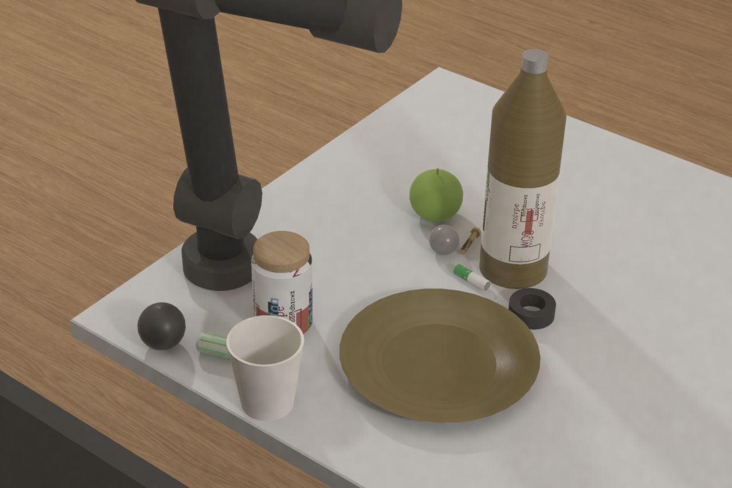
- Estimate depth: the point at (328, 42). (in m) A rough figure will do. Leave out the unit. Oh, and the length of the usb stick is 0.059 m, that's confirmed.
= 3.6
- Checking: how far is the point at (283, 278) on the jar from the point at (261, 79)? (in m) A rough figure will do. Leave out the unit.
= 2
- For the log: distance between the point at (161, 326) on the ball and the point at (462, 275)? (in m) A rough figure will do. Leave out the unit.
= 0.4
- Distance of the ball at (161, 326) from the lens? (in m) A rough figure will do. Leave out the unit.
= 1.6
